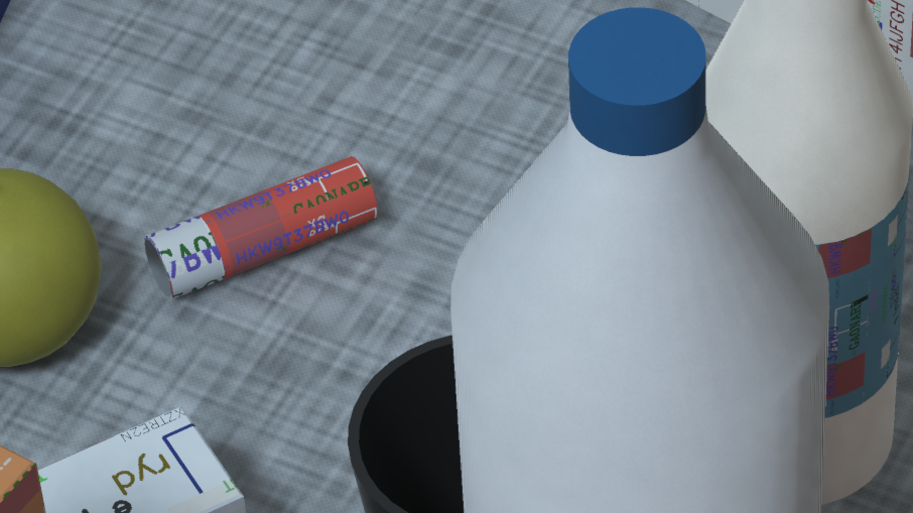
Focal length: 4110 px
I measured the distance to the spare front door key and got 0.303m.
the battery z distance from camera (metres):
1.255
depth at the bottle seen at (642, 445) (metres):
0.925
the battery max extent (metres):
0.072
